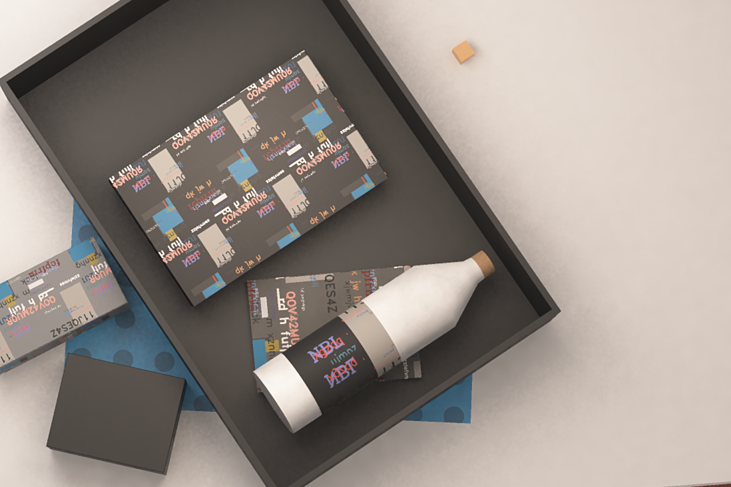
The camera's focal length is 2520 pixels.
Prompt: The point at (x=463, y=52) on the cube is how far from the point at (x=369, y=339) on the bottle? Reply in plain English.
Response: In the real scene, the point at (x=369, y=339) on the bottle and the point at (x=463, y=52) on the cube are separated by 0.39 m, point to point.

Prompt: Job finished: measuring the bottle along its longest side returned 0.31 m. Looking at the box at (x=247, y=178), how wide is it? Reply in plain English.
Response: For the box at (x=247, y=178), the width is 0.18 m.

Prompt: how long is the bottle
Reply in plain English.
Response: The span of the bottle along its longest direction is 0.31 m.

